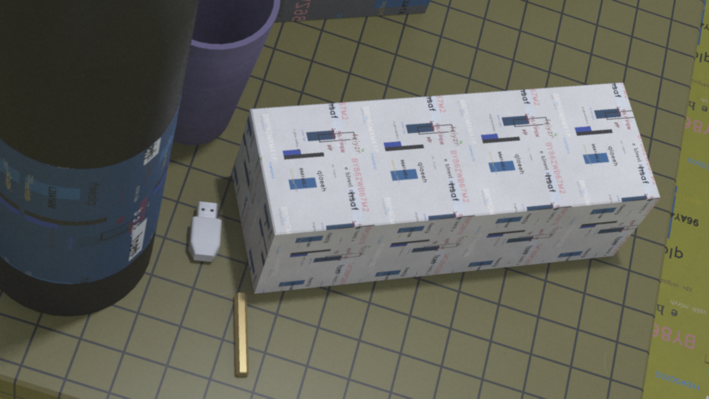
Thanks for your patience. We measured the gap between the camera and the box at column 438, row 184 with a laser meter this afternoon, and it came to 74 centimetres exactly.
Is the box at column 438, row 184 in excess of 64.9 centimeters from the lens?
Yep.

